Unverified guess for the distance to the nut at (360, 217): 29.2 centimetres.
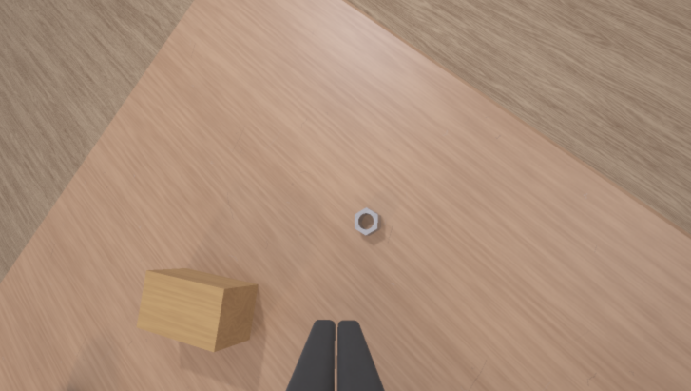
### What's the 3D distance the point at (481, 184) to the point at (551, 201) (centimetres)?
That's roughly 3.2 cm.

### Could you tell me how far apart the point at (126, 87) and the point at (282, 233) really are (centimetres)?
It's about 140.1 cm.

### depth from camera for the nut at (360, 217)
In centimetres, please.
Estimated at 21.9 cm.

